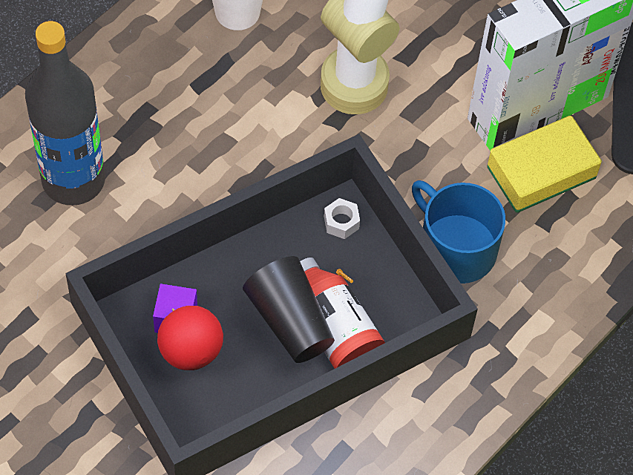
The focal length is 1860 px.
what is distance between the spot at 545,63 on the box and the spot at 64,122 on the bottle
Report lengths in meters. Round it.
0.6 m.
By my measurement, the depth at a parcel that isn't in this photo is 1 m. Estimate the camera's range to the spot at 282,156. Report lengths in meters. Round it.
2.2 m.
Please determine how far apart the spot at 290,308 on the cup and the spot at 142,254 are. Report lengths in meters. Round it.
0.2 m.
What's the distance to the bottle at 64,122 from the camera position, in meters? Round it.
2 m.
